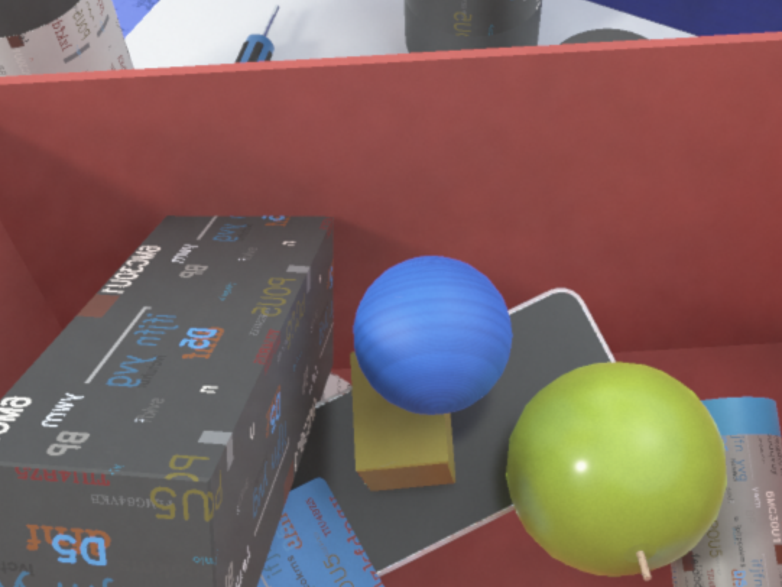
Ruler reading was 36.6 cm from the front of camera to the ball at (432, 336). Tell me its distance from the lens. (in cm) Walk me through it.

Depth ≈ 36.6 cm (as stated)
Answer: 36.6 cm
